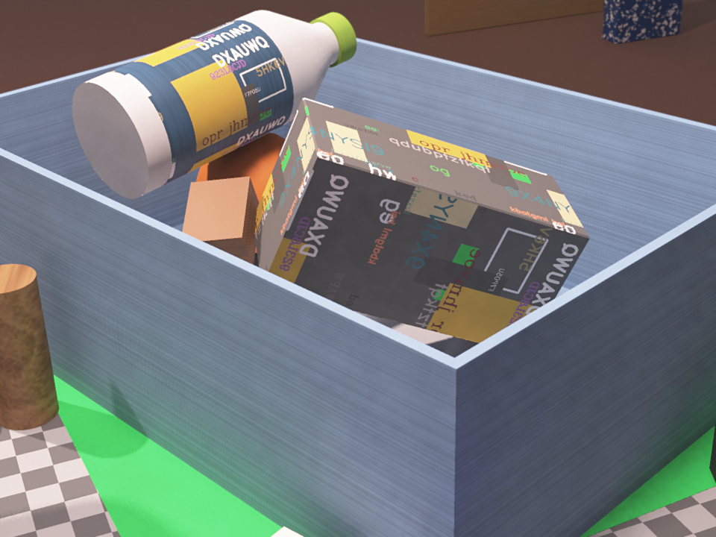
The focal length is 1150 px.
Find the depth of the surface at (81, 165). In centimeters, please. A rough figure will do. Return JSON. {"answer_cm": 70}
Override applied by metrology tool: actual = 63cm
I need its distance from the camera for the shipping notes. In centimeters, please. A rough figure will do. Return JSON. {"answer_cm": 63}
